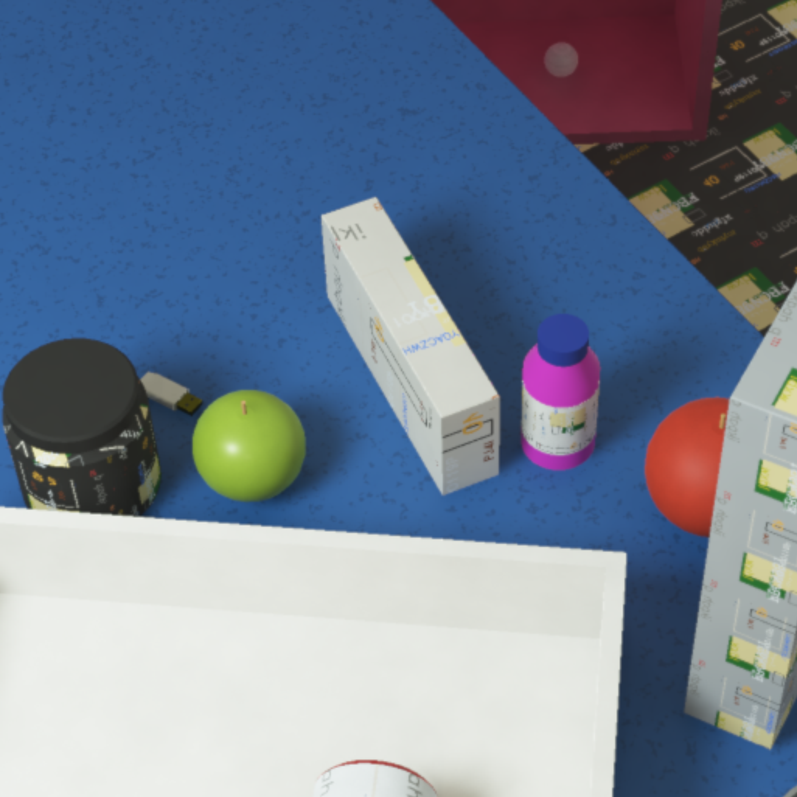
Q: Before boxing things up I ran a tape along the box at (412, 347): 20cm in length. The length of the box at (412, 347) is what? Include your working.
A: Actual size = 20.0 cm (as stated)
There's nothing to calculate: the length is 20.0 cm.
